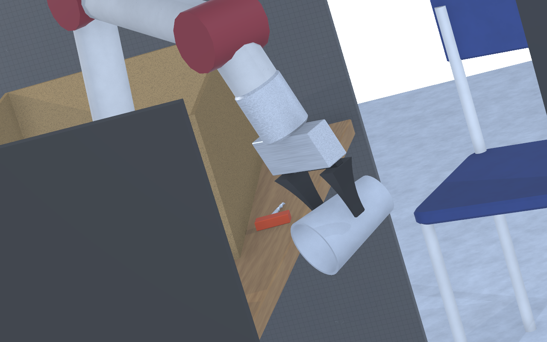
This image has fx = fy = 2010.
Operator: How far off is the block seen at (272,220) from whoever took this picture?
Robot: Looks like 2.97 m.
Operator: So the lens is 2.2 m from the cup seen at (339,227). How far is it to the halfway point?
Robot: That comes to 1.1 m.
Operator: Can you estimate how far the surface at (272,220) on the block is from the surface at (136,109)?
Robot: Straight line: 0.53 m.
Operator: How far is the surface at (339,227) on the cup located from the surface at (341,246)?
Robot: I get 0.02 m.
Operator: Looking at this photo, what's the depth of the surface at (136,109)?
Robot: 3.36 m.
